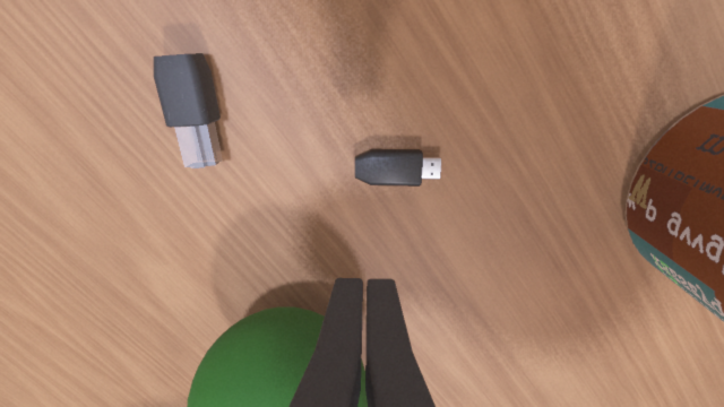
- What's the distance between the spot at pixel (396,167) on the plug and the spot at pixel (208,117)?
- I'd say 6.7 centimetres.
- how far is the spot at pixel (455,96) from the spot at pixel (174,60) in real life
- Somewhere around 9.4 centimetres.
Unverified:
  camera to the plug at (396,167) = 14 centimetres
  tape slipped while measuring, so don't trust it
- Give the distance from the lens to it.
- It's about 13.7 centimetres away.
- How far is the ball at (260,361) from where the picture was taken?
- Approximately 12.3 centimetres.
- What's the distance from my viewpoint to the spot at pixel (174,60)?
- 12.1 centimetres, roughly.
